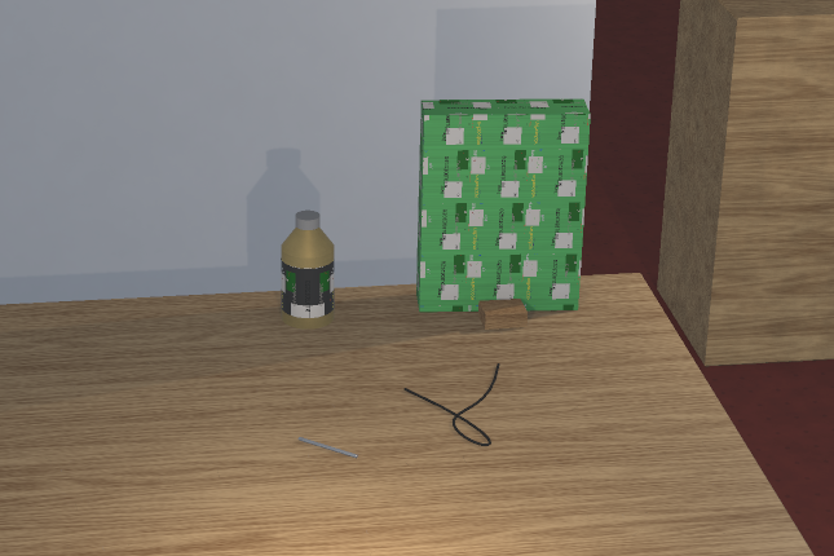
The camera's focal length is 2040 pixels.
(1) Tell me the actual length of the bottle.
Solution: Approx. 15 centimeters.
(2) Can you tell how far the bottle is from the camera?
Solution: Approx. 244 centimeters.
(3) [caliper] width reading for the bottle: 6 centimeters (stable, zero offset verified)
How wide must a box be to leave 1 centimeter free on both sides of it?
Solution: 8 centimeters.
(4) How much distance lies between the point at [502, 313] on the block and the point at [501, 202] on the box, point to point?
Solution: Approx. 13 centimeters.
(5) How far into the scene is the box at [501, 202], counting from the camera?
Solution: Approx. 231 centimeters.
